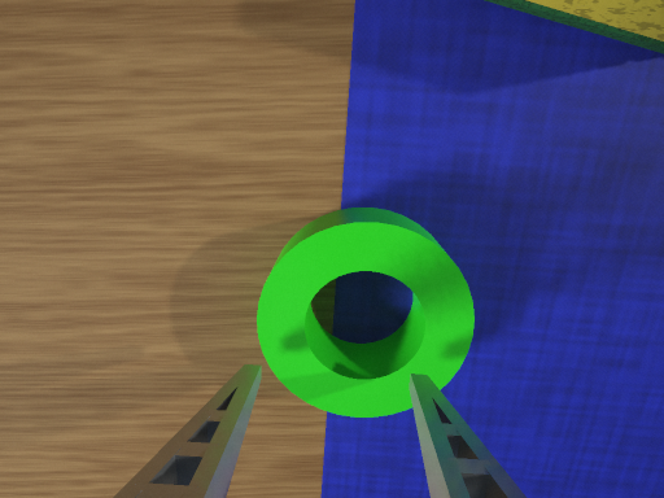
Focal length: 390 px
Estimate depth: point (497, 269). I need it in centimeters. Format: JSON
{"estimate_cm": 11.8}
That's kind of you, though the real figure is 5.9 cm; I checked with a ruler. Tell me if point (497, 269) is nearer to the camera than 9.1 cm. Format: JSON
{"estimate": true}
